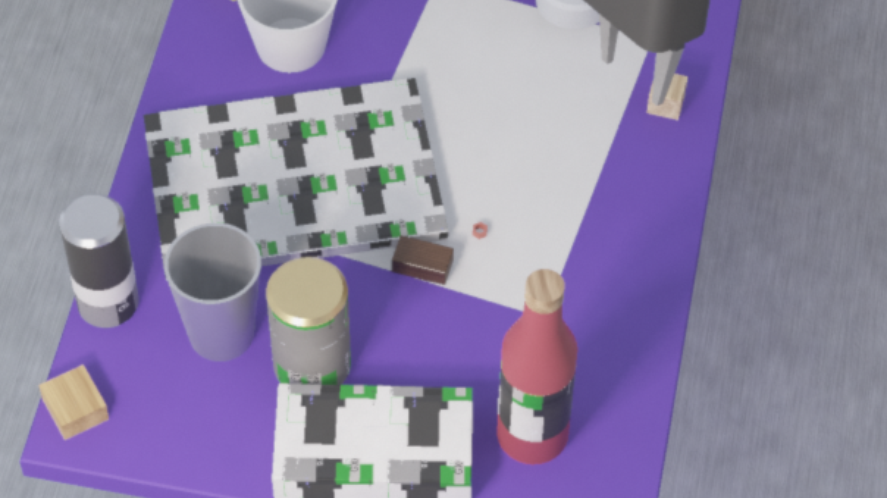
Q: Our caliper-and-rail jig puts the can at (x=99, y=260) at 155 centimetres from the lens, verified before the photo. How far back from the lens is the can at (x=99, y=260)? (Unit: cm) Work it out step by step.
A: Distance: about 155.0 cm (as stated)
There's nothing to calculate: the depth is 155.0 cm.
